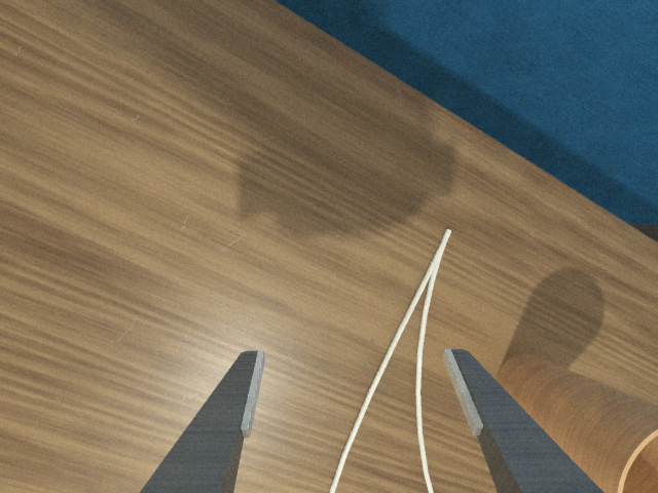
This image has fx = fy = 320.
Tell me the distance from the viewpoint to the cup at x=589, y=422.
173mm.

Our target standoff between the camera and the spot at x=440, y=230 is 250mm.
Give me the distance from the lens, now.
228mm.

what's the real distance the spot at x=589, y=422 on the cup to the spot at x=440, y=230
133mm.

